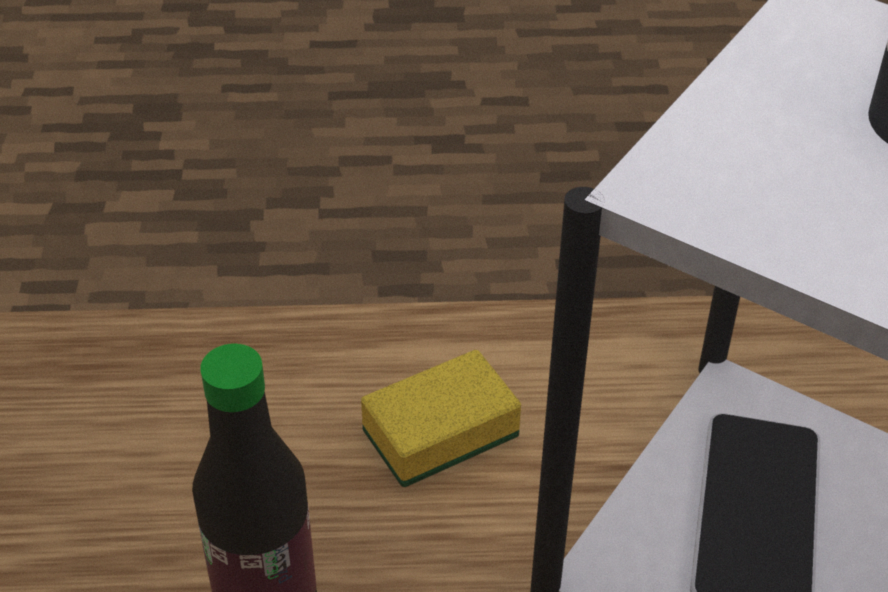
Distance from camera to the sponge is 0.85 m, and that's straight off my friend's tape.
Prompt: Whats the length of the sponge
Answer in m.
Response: 0.09

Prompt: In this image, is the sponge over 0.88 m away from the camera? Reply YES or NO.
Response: NO

